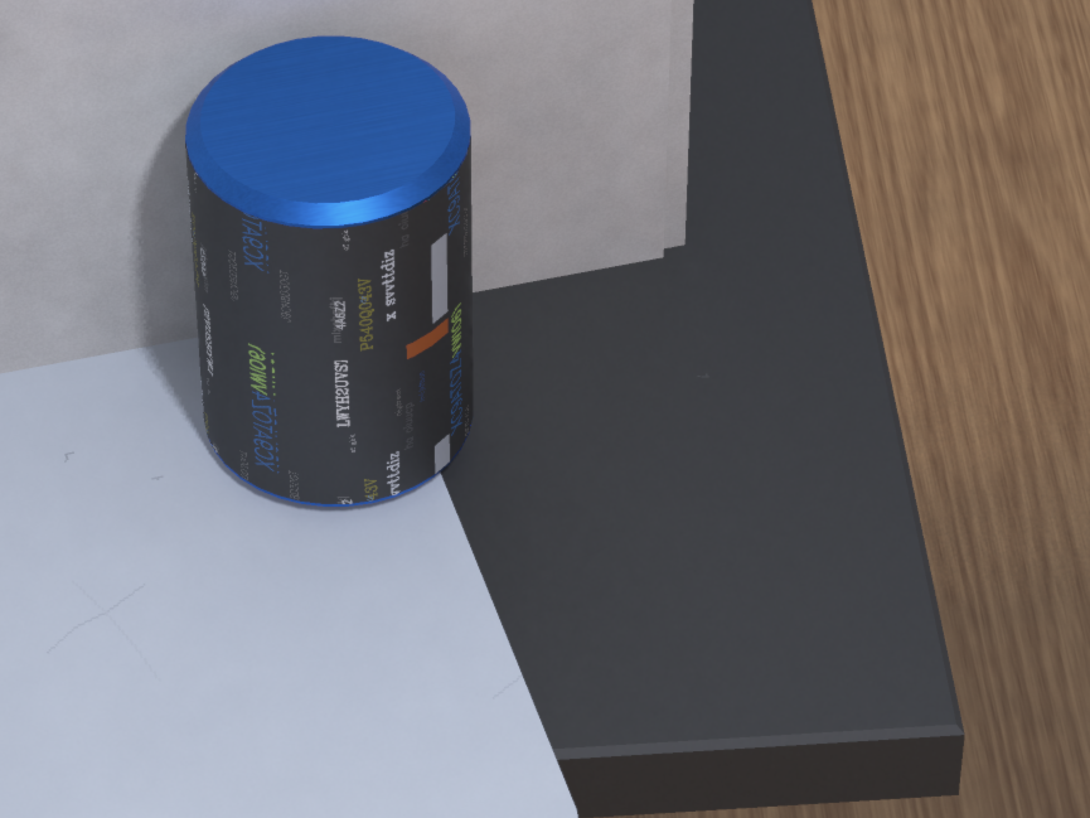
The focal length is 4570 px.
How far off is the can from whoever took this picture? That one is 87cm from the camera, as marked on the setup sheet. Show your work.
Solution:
Depth ≈ 87.0 cm (your figure)
No estimate is needed, so the answer is 87.0 cm.
